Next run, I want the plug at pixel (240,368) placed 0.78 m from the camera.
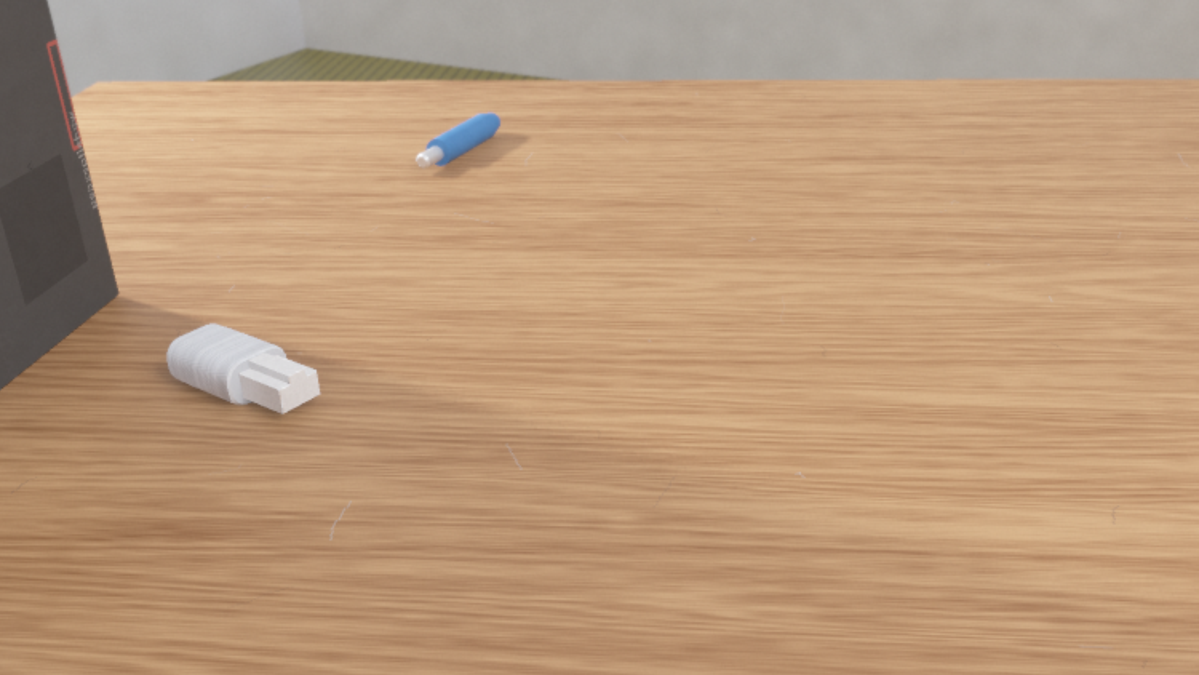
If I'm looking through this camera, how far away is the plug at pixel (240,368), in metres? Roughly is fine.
0.31 m
